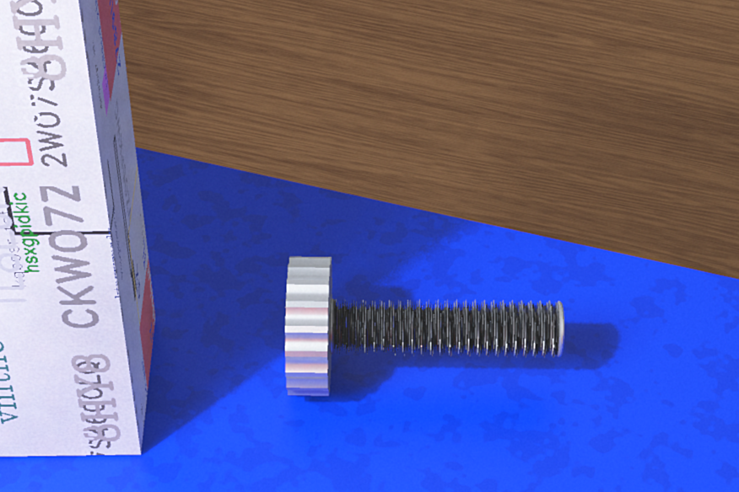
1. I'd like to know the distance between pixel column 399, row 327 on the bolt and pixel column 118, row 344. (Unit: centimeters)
7.9 cm.
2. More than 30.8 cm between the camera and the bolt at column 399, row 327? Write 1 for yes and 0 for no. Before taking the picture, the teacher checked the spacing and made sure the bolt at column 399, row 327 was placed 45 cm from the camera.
1.
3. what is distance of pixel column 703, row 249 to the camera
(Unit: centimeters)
173.6 cm.
